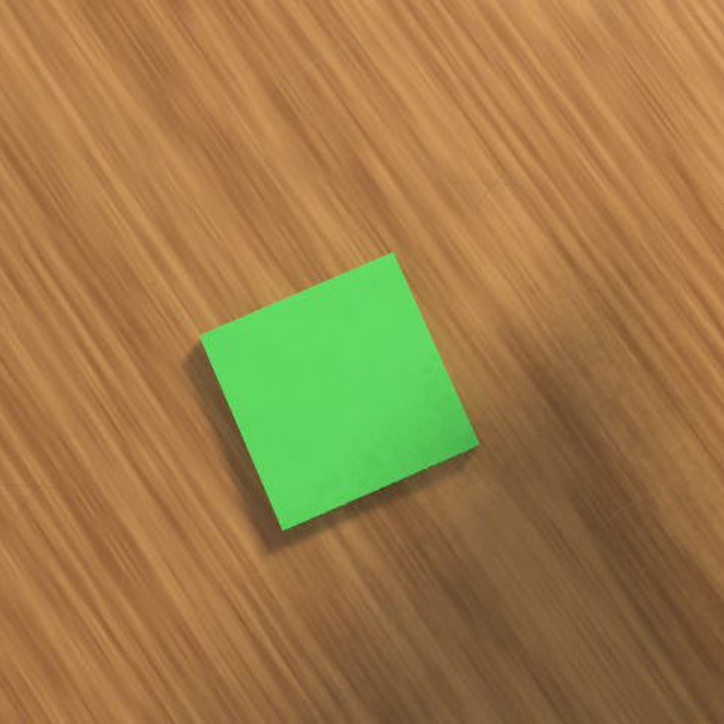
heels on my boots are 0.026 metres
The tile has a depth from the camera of 0.465 metres.
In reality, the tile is 0.061 metres wide.
